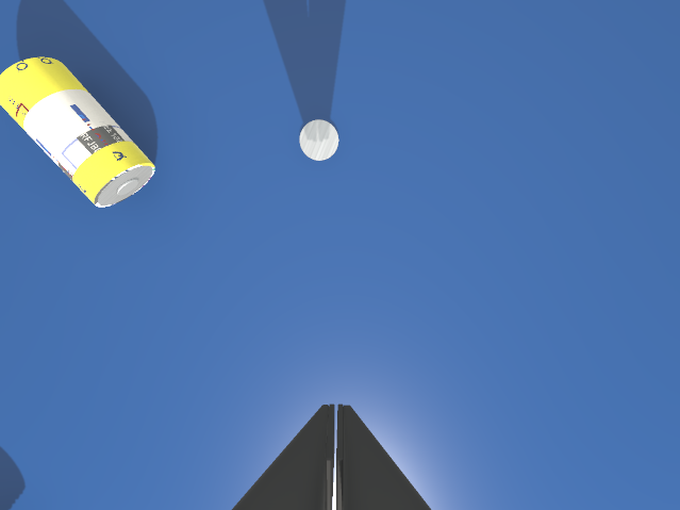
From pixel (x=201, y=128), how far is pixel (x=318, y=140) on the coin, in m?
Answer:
0.061 metres
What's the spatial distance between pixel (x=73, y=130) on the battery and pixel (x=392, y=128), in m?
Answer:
0.148 metres
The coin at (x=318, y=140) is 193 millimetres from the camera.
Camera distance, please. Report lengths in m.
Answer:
0.193 metres
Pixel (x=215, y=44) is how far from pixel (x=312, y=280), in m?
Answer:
0.131 metres
